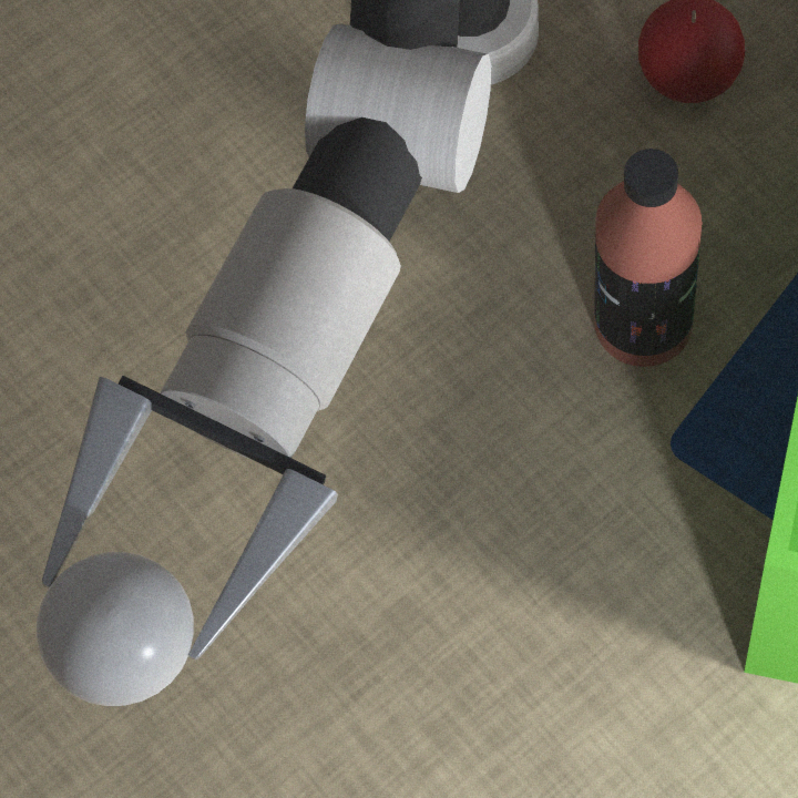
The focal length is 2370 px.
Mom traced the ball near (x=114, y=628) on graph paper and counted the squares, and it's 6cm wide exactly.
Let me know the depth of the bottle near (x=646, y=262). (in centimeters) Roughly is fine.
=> The depth is 124cm.
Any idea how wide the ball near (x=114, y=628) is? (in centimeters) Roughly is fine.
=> 6cm
